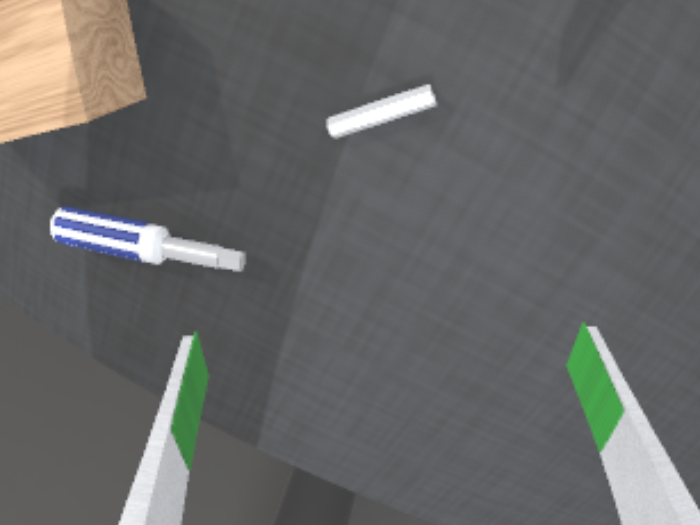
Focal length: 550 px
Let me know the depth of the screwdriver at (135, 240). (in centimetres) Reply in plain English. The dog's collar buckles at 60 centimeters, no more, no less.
It's about 22.6 cm away.
